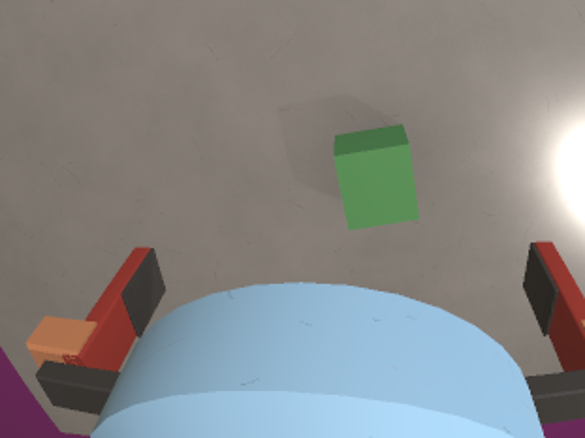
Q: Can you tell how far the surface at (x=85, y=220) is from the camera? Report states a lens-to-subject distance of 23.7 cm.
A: 23.7 cm
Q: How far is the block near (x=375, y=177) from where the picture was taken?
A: 18.3 cm
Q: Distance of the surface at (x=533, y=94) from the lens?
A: 18.3 cm
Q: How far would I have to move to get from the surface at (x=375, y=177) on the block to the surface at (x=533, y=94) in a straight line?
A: 7.9 cm
